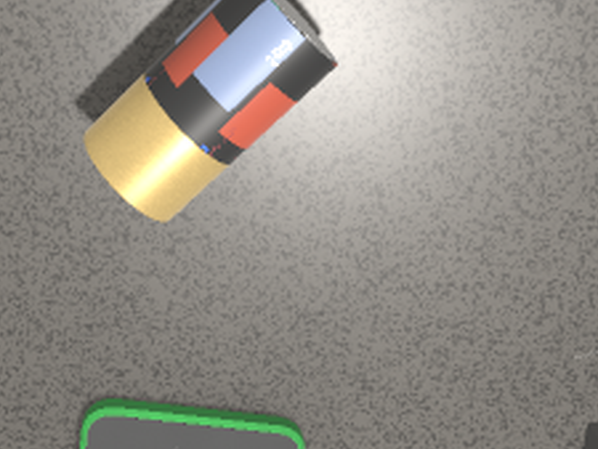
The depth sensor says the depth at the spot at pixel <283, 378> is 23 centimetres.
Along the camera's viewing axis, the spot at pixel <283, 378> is 23 centimetres out.
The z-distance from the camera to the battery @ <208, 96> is 18 centimetres.
